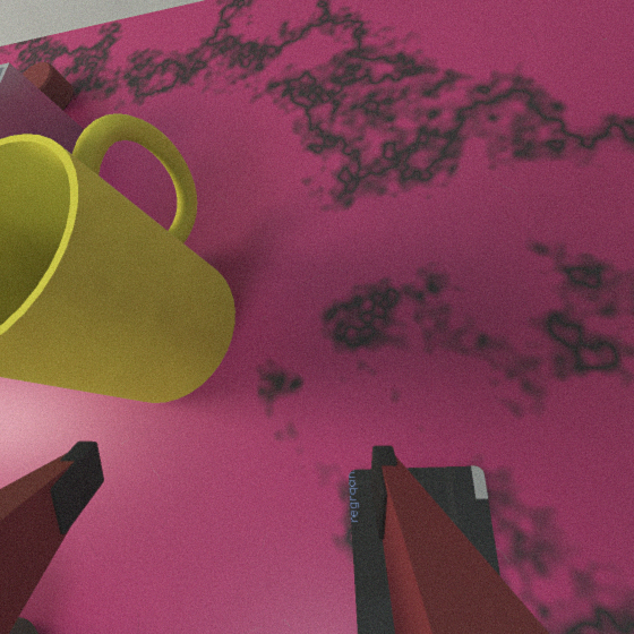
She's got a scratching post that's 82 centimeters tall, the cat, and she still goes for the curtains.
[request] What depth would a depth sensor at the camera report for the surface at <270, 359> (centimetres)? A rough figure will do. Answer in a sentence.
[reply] Seen from the camera, the surface at <270, 359> lies at a depth of 20 centimeters.
